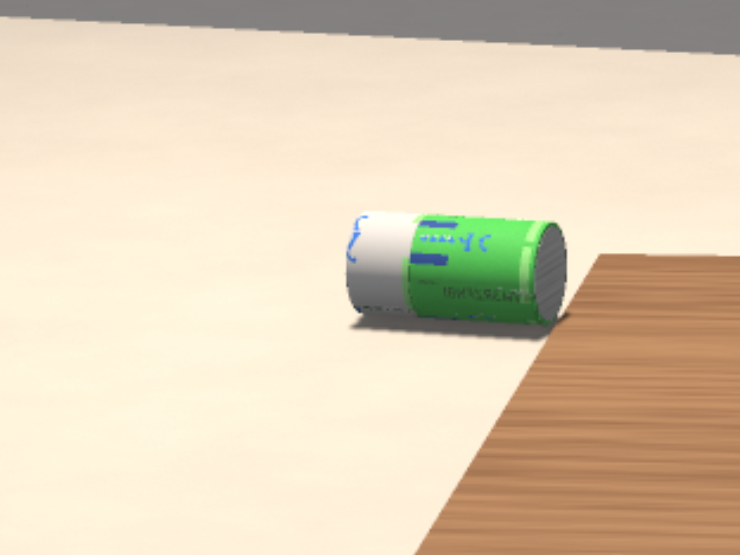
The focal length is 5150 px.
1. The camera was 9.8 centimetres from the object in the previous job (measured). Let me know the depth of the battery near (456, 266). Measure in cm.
127.5 centimetres.
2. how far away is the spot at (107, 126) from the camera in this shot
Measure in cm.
154.7 centimetres.
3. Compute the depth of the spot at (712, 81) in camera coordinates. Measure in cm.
159.3 centimetres.
